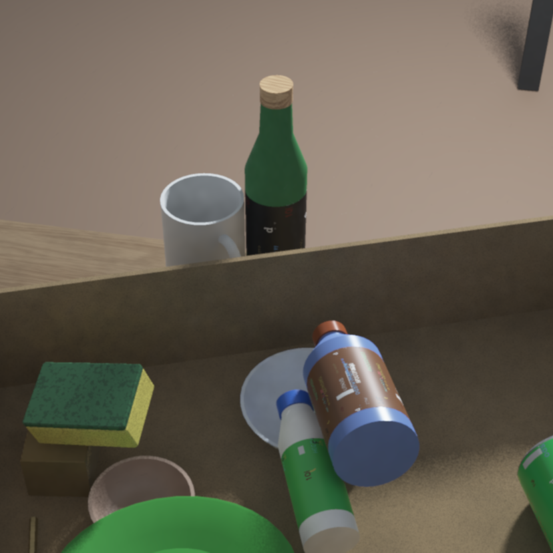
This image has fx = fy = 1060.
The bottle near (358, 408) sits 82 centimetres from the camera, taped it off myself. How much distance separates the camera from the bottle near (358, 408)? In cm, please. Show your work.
Depth ~ 82.0 cm (your figure)
So the depth is 82.0 cm.
